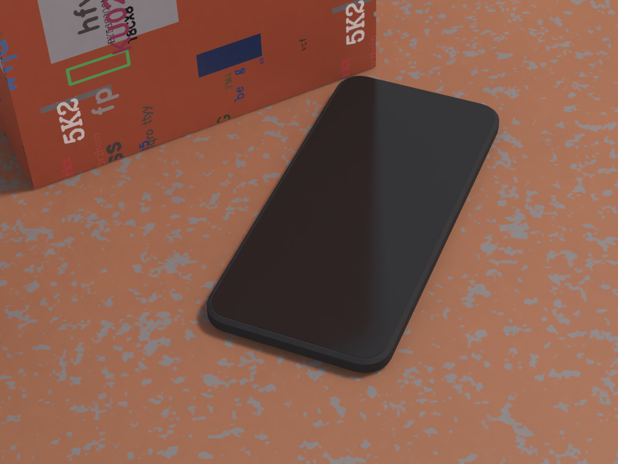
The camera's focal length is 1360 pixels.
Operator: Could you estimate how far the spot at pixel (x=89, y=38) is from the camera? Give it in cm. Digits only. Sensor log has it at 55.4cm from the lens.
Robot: 55.4
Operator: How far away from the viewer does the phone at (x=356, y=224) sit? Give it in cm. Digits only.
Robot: 56
